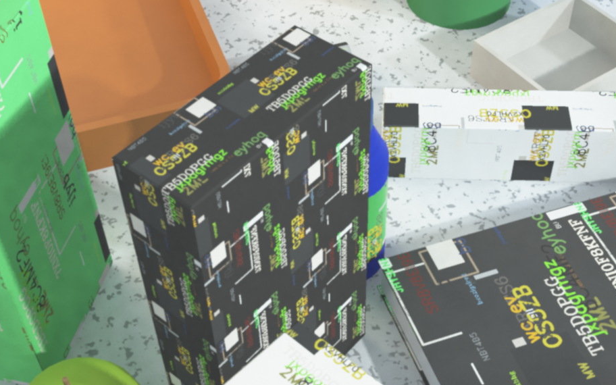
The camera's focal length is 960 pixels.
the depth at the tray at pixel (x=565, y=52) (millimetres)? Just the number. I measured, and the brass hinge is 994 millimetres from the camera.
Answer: 660
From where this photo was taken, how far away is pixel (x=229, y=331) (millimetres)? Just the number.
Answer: 385
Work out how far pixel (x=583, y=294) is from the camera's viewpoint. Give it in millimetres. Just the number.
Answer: 492
